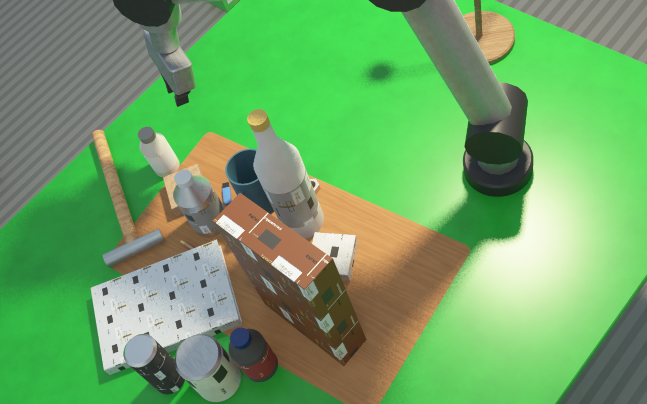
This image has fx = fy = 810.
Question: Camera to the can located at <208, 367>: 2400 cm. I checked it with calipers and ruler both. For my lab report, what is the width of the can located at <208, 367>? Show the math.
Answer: 2400 cm can't be right, so I'll go by the picture.
Distance: about 120.5 cm
Edges: (190, 385), (225, 351)
Size in the image = sqrt((225 - 190)^2 + (385 - 351)^2) = 49 px
Physical size = distance * size in the image / focal length = 120.5 * 49 / 810 = 7.3 cm
